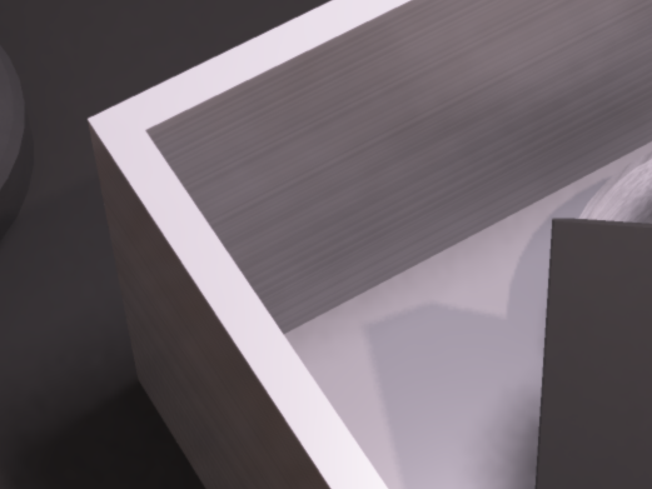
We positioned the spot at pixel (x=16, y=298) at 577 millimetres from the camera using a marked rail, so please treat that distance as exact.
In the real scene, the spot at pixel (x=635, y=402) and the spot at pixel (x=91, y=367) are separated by 163 millimetres, point to point.
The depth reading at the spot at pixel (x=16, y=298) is 577 millimetres.
